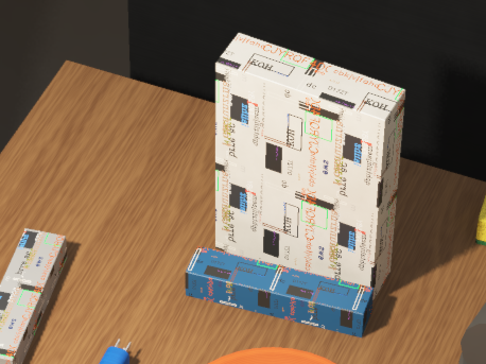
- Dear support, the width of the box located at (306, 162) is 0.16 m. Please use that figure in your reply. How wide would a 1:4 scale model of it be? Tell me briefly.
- It works out to 0.04 m.
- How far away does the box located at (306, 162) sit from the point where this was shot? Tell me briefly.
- 1.95 m from the camera.
